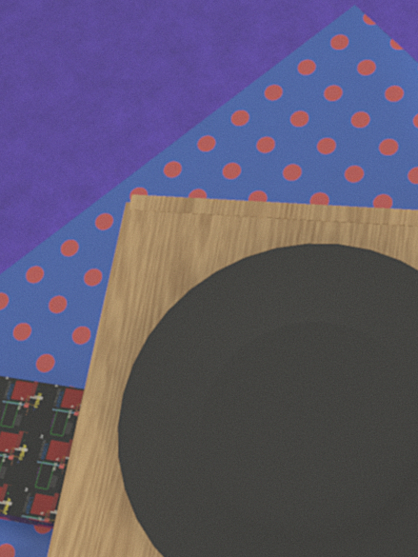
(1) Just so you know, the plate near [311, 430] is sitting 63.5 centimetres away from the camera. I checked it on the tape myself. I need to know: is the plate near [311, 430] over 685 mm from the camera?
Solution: No
